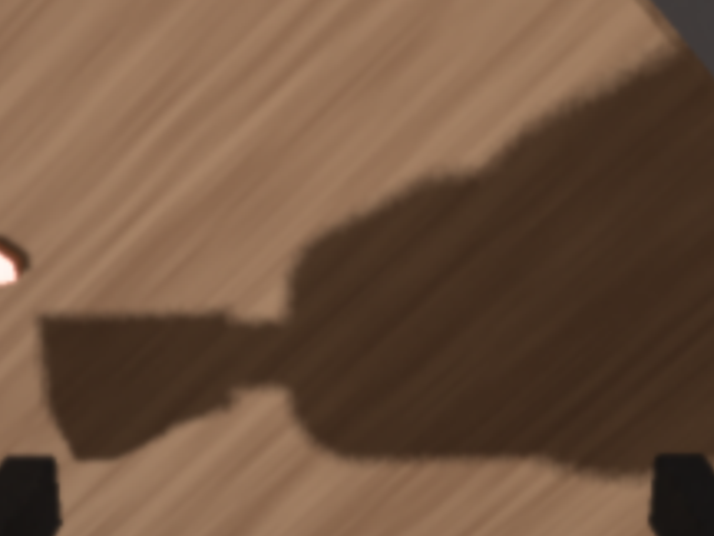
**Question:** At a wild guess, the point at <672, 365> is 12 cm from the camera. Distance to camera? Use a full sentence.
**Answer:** Seen from the camera, the point at <672, 365> lies at a depth of 11.1 cm.

